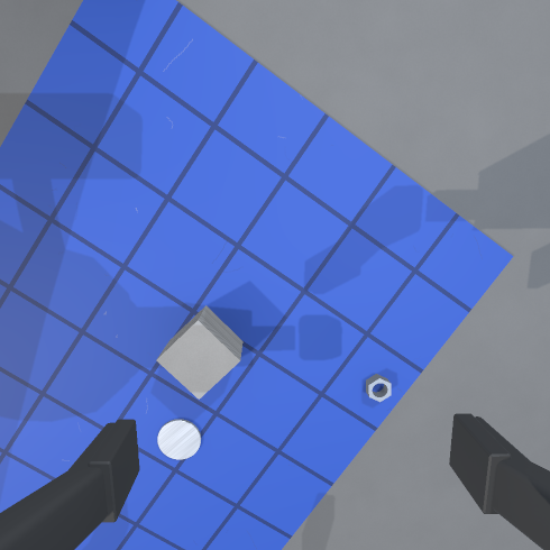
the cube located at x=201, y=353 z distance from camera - 194 mm
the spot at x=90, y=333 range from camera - 221 mm
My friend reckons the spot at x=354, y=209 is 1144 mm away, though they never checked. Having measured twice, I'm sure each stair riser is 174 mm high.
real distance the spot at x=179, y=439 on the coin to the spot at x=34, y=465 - 88 mm
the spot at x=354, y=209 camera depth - 215 mm
